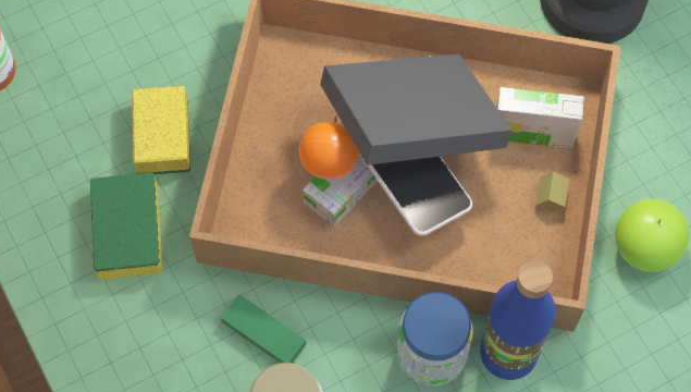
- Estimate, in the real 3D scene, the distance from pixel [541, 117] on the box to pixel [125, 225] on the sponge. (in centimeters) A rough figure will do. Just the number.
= 45
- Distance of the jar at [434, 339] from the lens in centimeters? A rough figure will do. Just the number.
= 136
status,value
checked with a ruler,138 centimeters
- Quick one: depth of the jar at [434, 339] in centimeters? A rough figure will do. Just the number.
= 138
